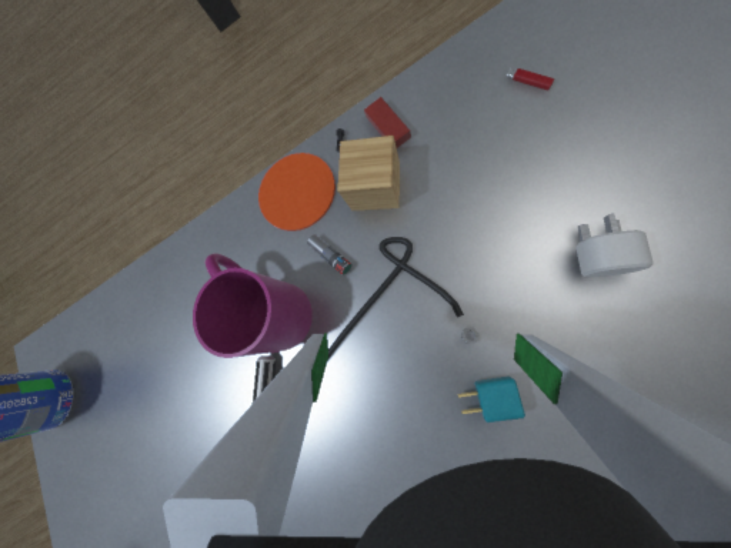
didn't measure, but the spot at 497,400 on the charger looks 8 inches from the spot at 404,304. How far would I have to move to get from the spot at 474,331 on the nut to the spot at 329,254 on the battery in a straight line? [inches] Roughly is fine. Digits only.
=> 6
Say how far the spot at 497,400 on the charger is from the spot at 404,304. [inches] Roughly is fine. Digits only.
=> 4
